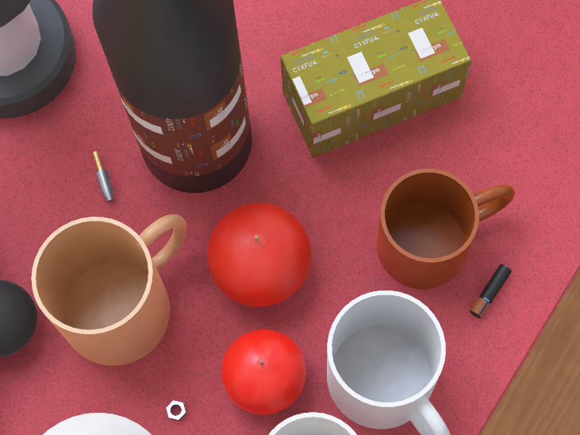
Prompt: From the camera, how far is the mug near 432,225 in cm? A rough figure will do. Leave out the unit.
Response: 101

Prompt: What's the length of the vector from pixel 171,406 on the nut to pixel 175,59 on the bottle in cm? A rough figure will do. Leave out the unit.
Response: 29

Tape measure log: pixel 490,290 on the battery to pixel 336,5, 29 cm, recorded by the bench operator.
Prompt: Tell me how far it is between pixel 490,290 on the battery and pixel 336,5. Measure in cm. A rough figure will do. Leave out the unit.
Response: 29

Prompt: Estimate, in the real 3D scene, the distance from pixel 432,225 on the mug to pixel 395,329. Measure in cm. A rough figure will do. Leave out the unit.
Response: 9

